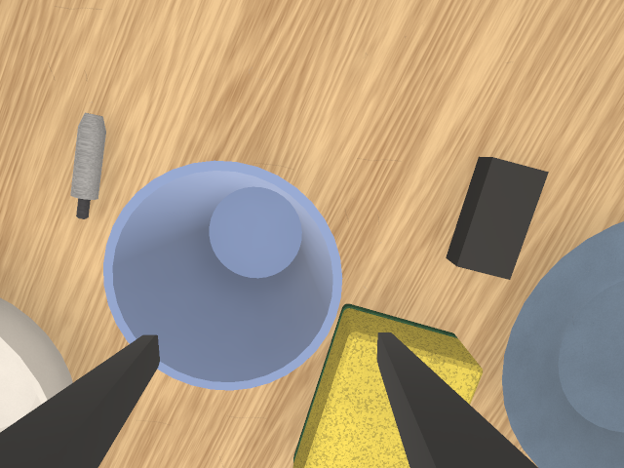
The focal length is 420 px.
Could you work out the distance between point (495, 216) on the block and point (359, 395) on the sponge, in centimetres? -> 10.6 cm
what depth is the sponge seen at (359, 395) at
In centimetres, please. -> 19.6 cm
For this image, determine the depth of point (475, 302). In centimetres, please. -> 23 cm
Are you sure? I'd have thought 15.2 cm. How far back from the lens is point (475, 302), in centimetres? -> 23 cm
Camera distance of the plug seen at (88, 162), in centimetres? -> 20.3 cm
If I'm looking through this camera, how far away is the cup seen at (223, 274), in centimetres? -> 21.4 cm
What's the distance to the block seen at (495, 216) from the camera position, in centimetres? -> 20.4 cm
